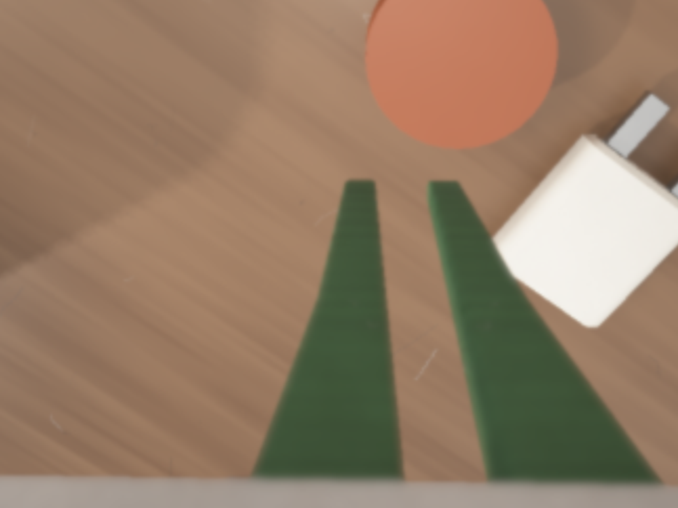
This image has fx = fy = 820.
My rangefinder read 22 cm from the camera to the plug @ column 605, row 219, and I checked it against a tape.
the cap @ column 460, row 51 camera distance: 19.7 cm.
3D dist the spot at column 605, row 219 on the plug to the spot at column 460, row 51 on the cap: 6.2 cm.
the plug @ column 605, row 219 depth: 22 cm.
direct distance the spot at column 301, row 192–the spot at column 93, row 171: 6 cm.
